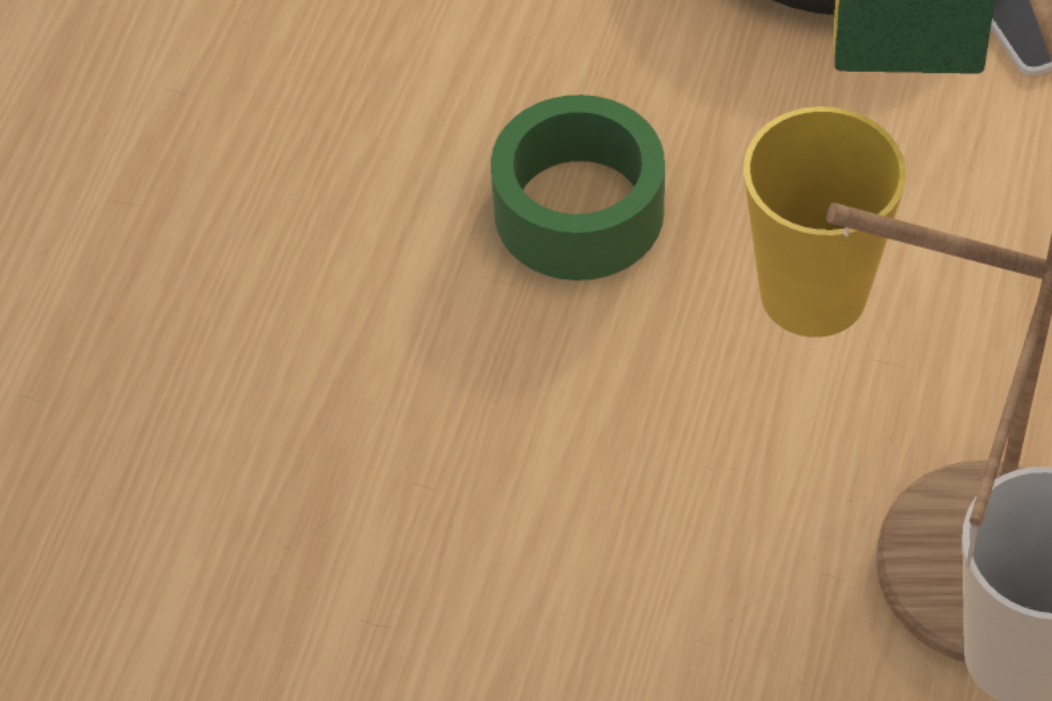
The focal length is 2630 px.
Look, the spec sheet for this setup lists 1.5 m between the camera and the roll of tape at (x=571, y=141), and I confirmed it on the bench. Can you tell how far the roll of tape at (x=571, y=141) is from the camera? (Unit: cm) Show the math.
Depth ≈ 150.0 cm (as stated)
No estimate is needed, so the answer is 150.0 cm.
